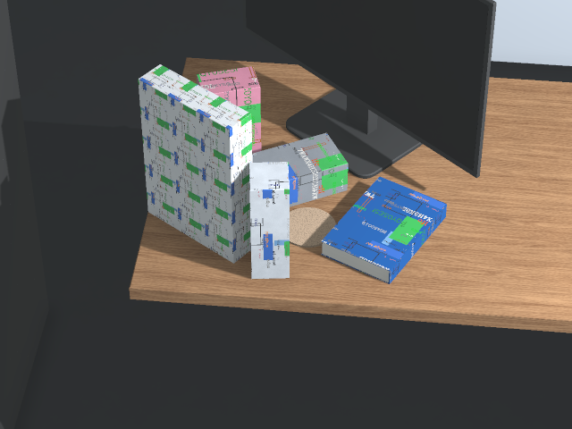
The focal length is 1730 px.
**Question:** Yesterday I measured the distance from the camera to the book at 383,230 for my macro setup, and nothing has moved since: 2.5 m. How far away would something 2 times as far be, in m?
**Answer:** 5 m.

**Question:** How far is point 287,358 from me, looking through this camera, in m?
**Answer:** Approx. 3.21 m.

